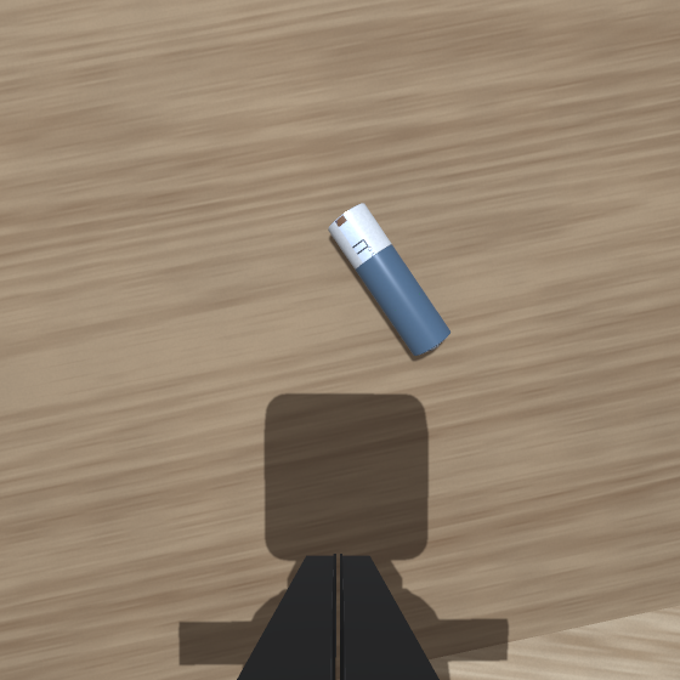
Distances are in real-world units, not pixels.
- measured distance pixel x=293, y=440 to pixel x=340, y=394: 2.3 centimetres.
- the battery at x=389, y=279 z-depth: 13.9 centimetres.
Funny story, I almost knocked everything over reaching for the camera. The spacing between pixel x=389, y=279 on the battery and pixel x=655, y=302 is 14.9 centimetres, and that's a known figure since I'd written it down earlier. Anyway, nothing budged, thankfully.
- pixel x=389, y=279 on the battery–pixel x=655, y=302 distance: 14.9 centimetres.
